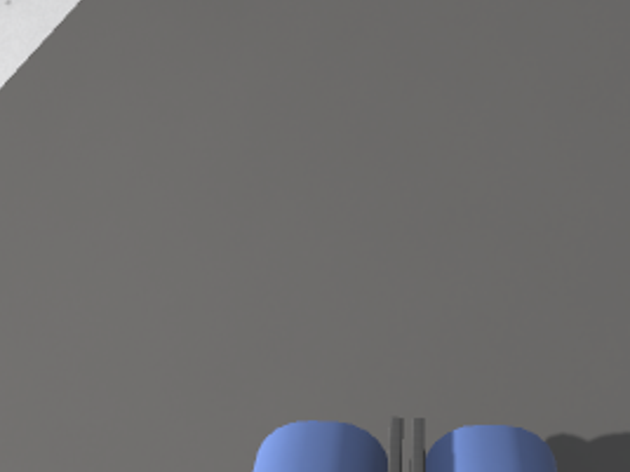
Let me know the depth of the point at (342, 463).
~3.5 inches
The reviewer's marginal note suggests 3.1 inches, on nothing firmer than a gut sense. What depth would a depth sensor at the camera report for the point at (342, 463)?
~3.5 inches
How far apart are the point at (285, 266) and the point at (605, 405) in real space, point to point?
~1.9 inches
